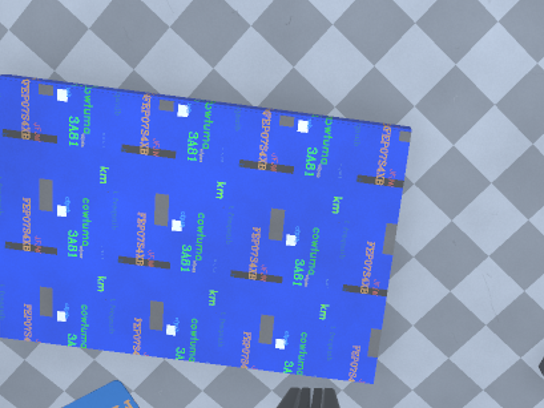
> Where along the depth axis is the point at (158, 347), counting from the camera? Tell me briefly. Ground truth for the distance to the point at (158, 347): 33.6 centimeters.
In camera coordinates, the point at (158, 347) has a depth of 33.6 centimeters.
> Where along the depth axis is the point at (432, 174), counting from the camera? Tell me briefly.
The depth of the point at (432, 174) is 30.5 centimeters.
